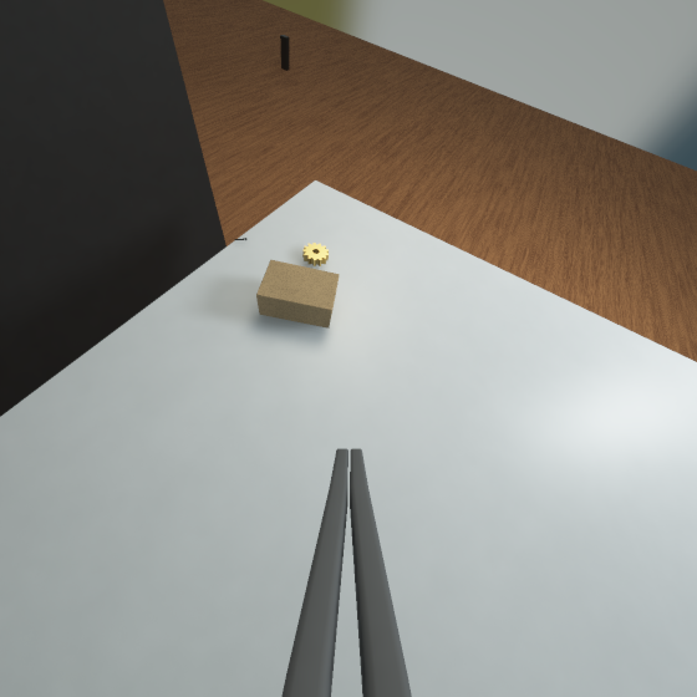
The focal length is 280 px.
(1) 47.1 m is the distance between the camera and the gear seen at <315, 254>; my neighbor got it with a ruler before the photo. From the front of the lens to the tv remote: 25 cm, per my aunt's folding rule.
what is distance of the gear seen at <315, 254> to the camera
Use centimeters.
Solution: About 47.1 cm, going by the photo. Is 47.1 m a typo?
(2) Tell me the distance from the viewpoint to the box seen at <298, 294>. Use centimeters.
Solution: Looks like 38.2 cm.
